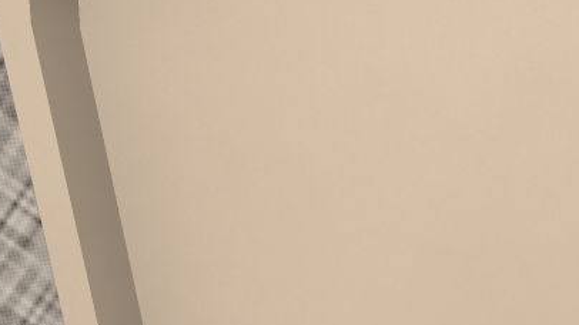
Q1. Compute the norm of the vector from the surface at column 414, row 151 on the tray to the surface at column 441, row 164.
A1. 0.5 centimeters

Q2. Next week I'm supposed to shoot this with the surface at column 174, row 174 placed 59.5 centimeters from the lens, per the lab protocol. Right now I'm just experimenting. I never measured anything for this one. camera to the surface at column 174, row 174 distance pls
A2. About 12.4 centimeters from the camera.

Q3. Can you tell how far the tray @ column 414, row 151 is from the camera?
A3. Roughly 11.8 centimeters.

